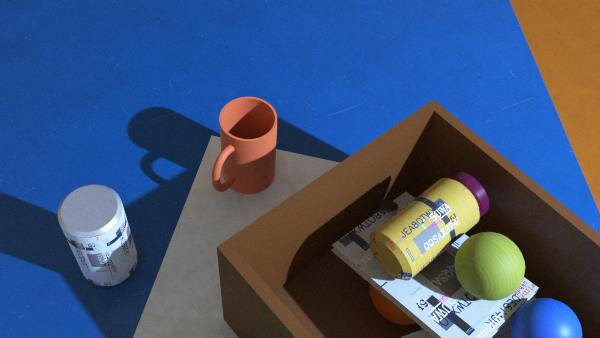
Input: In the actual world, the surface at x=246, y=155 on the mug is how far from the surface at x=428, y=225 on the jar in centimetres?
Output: 24.2
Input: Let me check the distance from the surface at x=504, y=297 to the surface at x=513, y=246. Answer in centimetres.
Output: 5.2
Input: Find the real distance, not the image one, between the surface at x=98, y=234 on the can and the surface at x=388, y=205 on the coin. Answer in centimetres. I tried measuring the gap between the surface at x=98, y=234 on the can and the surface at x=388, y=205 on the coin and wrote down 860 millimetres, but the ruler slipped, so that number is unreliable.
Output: 31.8
